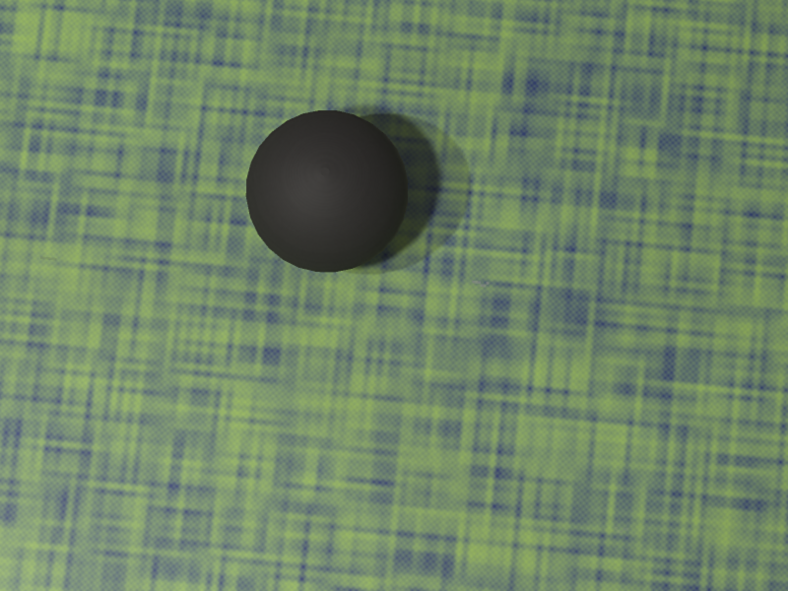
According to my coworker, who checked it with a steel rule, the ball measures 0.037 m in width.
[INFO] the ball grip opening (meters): 0.037
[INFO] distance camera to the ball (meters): 0.617
